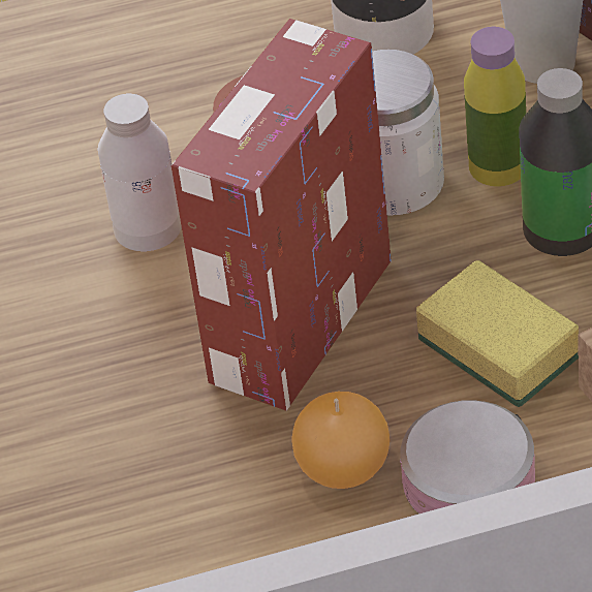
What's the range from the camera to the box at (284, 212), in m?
Roughly 1.63 m.
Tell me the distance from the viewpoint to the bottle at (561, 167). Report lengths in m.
It's about 1.75 m away.
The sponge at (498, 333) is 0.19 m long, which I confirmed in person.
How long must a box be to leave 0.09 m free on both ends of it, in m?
It works out to 0.37 m.
